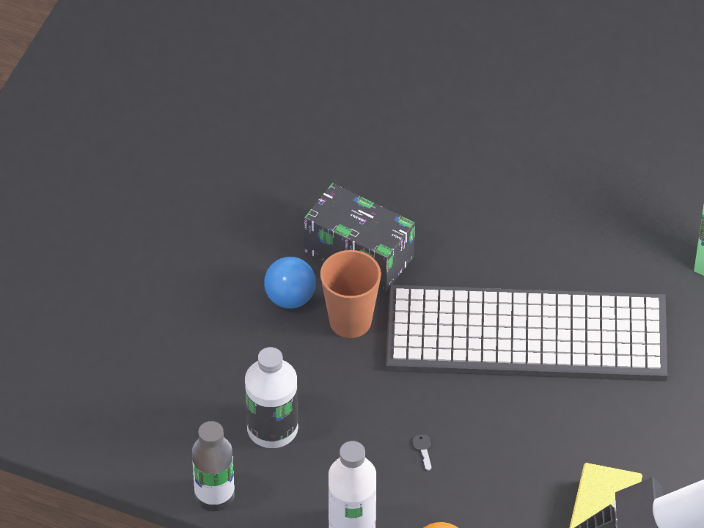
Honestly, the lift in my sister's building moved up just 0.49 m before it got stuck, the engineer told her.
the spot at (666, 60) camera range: 4.22 m.
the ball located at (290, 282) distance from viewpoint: 3.9 m.
